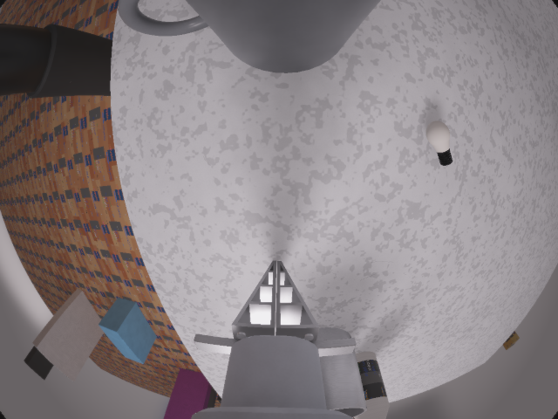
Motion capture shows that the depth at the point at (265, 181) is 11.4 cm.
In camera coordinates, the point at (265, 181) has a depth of 11.4 cm.
